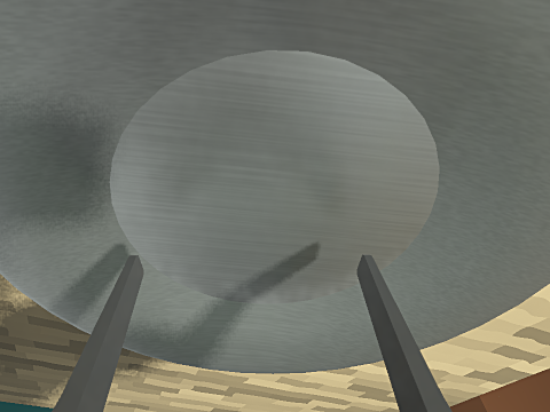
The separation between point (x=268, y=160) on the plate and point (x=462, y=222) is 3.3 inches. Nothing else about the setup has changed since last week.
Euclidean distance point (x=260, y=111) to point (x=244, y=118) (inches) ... 0.2
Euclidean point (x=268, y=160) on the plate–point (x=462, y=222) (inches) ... 3.3
